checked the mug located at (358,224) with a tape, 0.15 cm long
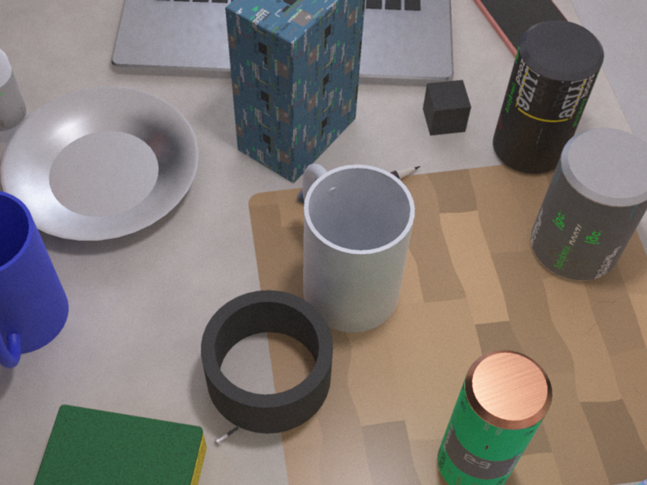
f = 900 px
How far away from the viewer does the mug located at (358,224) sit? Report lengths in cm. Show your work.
0.15 cm can't be right, so I'll go by the picture.
Real size: about 13.4 cm
Edge pixels: (358, 164), (358, 331)
Size in pixels = 331 - 164 = 167 px
Depth = focal length * real size / size in pixels = 900 * 13.4 / 167 = 72.2 cm
